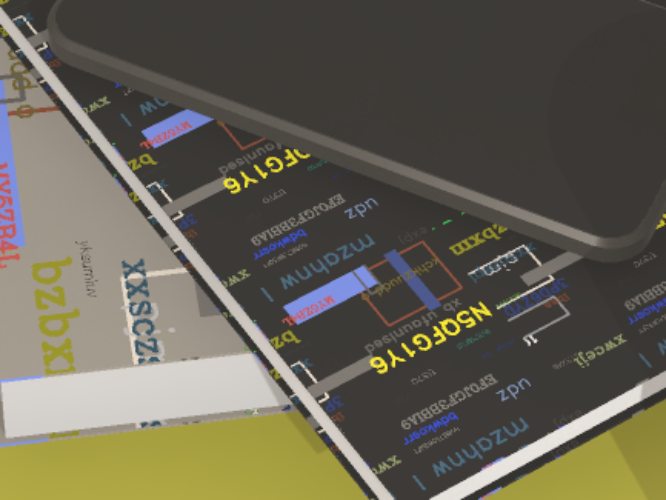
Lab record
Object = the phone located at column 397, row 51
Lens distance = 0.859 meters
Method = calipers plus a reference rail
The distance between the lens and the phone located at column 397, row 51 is 0.859 meters.
